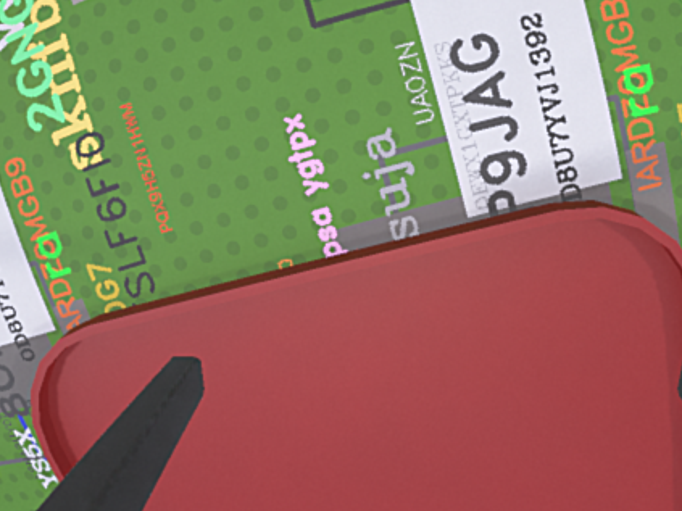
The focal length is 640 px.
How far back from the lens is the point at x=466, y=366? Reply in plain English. The camera sees the point at x=466, y=366 at a depth of 9.7 inches.
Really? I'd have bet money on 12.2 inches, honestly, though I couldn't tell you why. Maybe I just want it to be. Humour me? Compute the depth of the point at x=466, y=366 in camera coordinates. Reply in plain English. The distance from the camera to the point at x=466, y=366 is 9.7 inches.
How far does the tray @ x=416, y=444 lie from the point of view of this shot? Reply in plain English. Seen from the camera, the tray @ x=416, y=444 lies at a depth of 10.2 inches.
